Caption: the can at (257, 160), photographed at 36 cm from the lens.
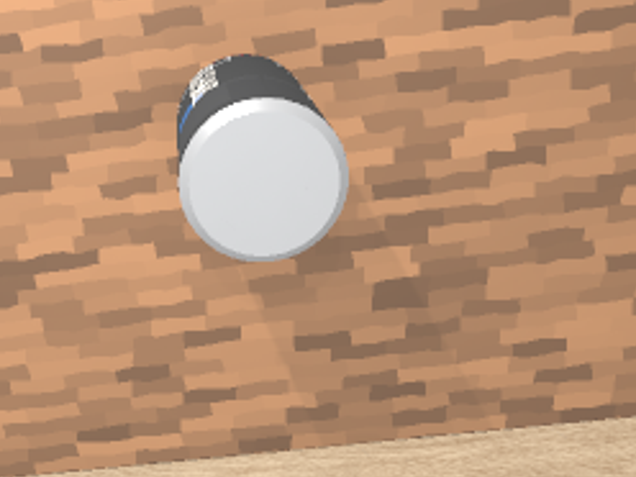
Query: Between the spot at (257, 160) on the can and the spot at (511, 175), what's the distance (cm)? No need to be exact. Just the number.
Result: 19
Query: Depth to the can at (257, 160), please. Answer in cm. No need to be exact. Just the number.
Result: 36
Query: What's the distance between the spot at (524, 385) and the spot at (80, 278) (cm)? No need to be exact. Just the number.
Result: 25
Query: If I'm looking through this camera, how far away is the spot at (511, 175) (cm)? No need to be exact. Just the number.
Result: 51
